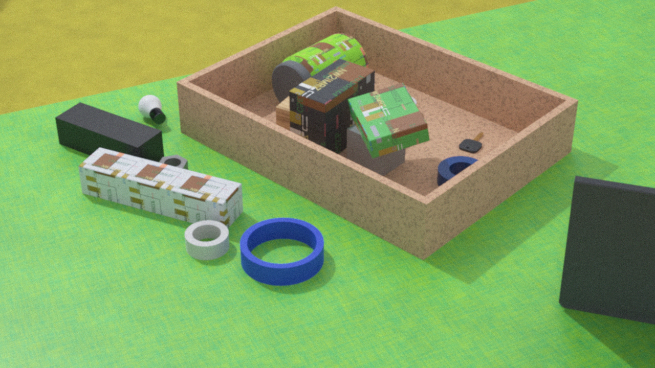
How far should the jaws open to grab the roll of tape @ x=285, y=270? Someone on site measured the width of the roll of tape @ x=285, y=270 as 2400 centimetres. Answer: It looks closer to 8.9 centimetres, so I'd double-check that 2400 centimetres.
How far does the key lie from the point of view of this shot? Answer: 141.9 centimetres
